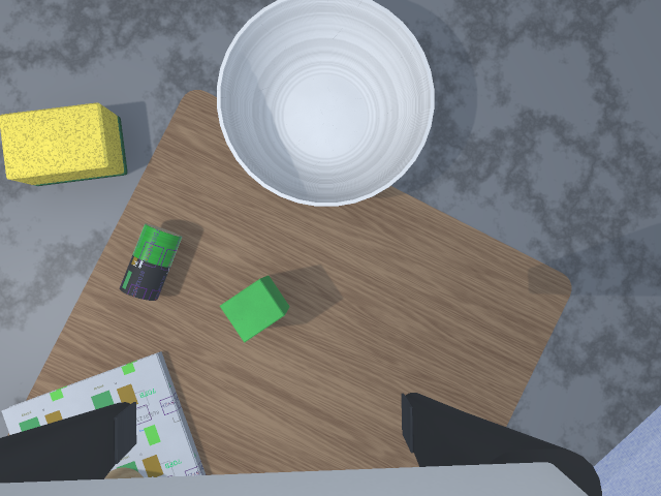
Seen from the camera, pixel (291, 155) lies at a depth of 0.381 metres.
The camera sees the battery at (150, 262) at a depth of 0.351 metres.
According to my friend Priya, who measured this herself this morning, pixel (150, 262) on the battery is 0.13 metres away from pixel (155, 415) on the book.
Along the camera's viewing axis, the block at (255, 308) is 0.304 metres out.
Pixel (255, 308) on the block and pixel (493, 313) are 0.207 metres apart.
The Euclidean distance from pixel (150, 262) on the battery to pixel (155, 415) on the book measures 0.13 metres.
